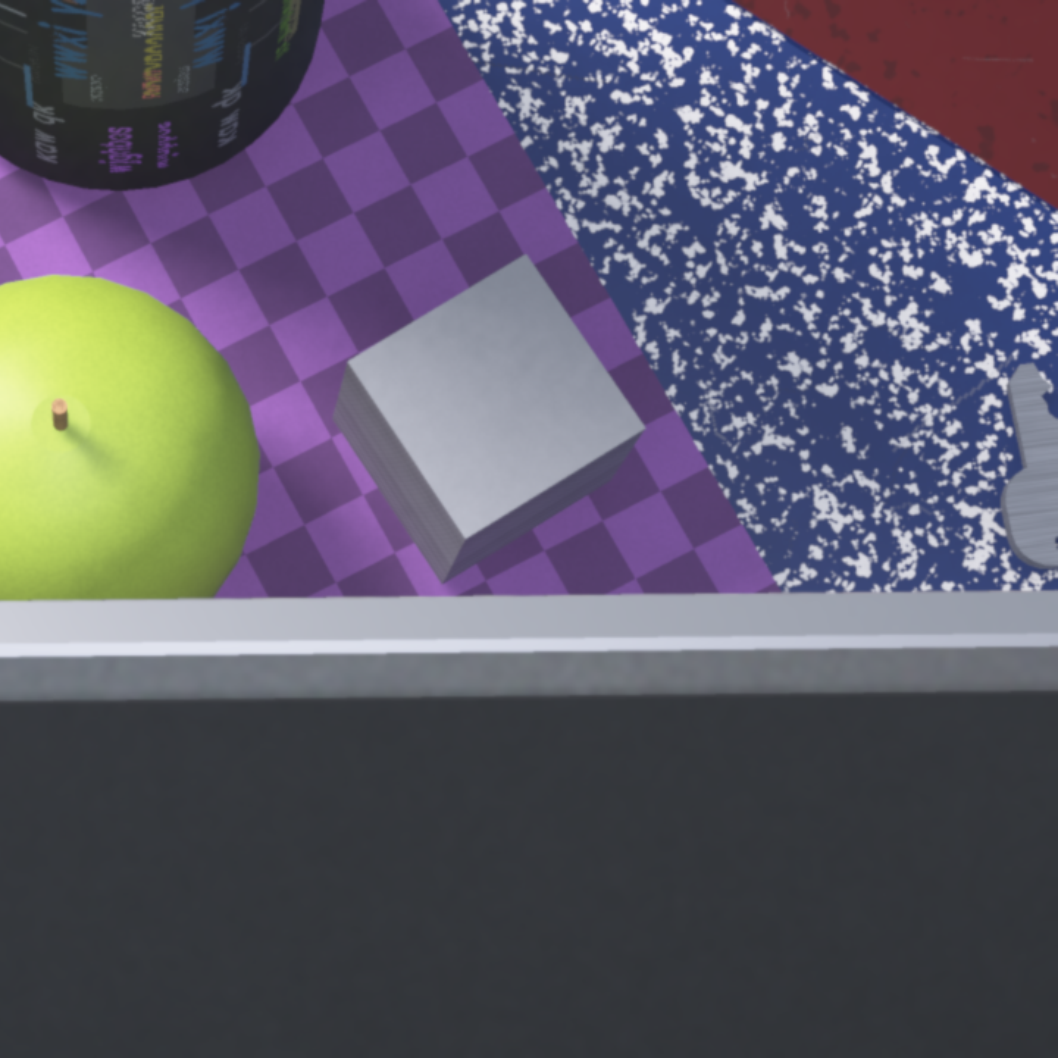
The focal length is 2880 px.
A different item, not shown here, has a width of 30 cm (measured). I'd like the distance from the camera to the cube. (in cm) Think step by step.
True size: about 4.6 cm
Endpoints: (379, 487), (590, 347)
Apparent size = sqrt((590 - 379)^2 + (487 - 347)^2) = 253 px
Depth = focal length * true size / apparent size = 2880 * 4.6 / 253 = 52.4 cm
